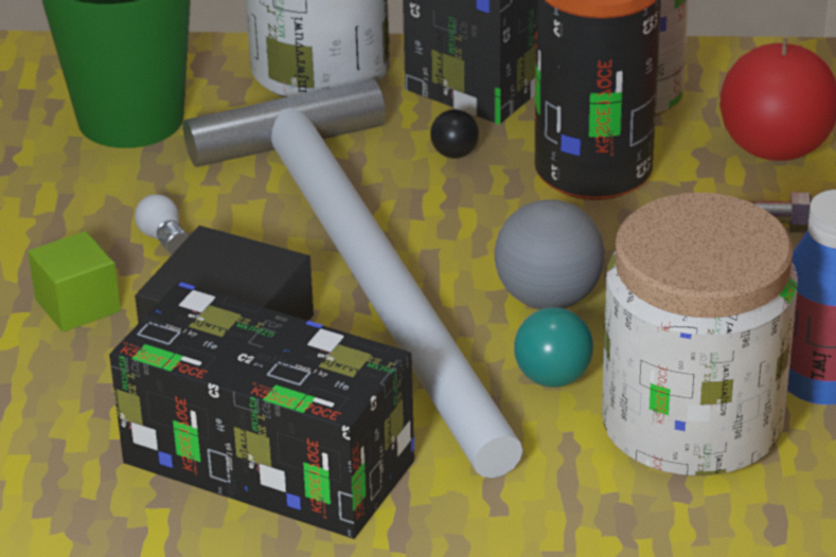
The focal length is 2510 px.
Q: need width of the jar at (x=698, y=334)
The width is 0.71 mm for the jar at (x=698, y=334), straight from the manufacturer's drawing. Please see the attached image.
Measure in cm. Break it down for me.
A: 0.71 mm can't be right, so I'll go by the picture.
Depth ≈ 117.0 cm
Endpoints: (605, 325), (791, 342)
Span in the image = √((791 - 605)² + (342 - 325)²) = 187 px
True span = depth × span in the image / focal length = 117.0 × 187 / 2510 = 8.7 cm
